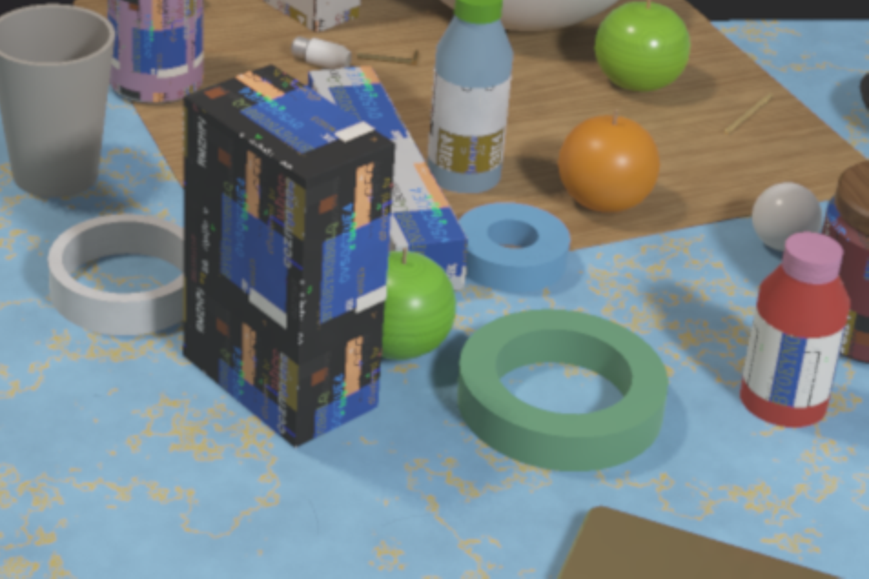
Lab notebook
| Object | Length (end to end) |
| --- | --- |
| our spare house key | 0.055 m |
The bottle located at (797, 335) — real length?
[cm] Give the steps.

Depth ≈ 110.1 cm
Edges: (778, 424), (817, 233)
Size in pixels = √((817 − 778)² + (424 − 233)²) = 195 px
Focal length ≈ 2010 px
Physical size = depth × size in pixels / focal length = 110.1 × 195 / 2010 = 10.7 cm
